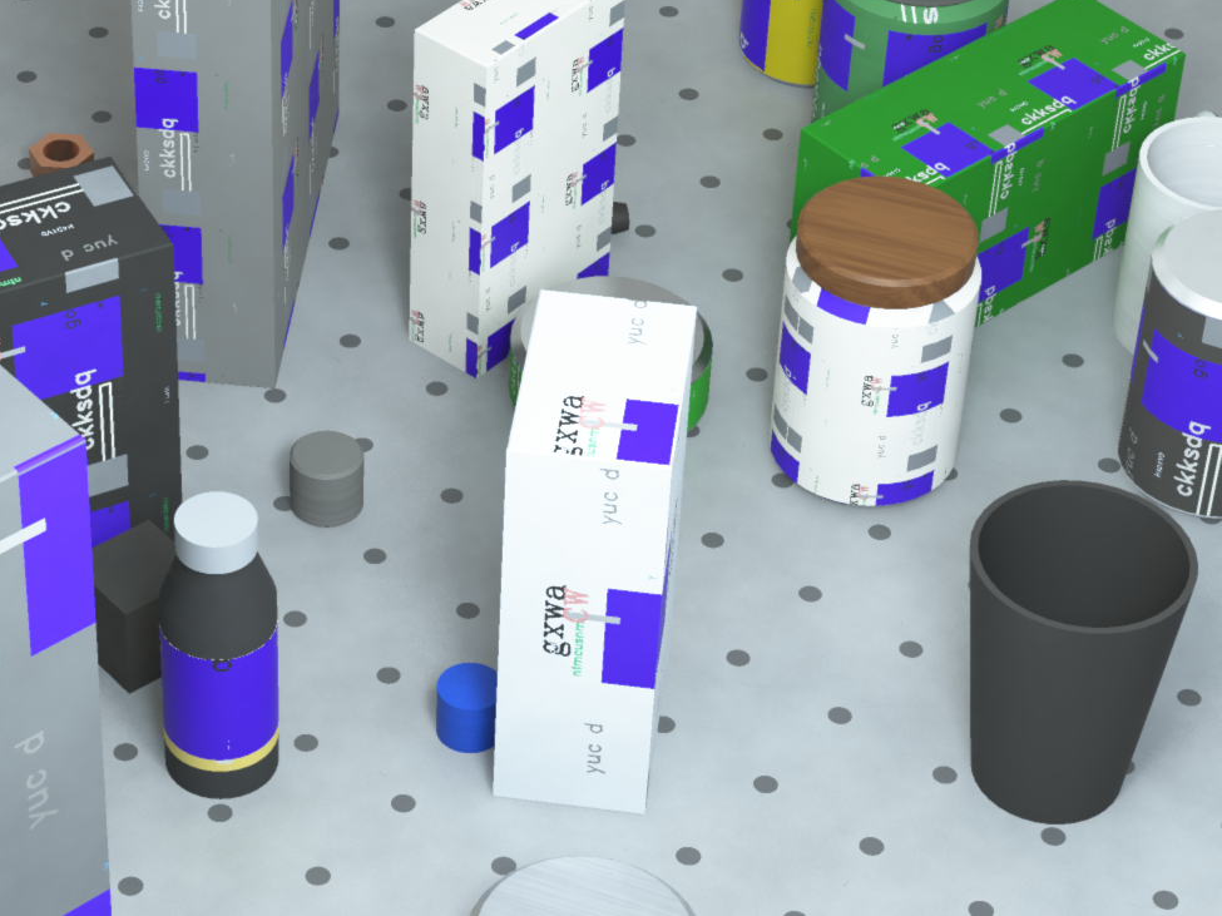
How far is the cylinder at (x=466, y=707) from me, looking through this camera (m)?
1.42 m
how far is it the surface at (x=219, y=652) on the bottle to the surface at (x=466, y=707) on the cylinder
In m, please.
0.11 m
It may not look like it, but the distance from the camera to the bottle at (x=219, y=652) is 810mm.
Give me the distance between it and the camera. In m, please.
0.81 m
